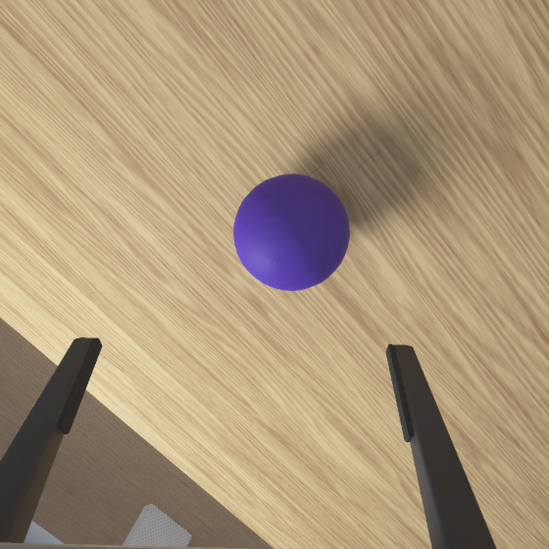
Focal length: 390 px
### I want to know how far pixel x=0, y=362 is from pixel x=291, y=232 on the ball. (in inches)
96.4

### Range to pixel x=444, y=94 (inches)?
7.7

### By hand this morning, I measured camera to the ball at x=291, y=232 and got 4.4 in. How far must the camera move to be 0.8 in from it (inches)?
3.6

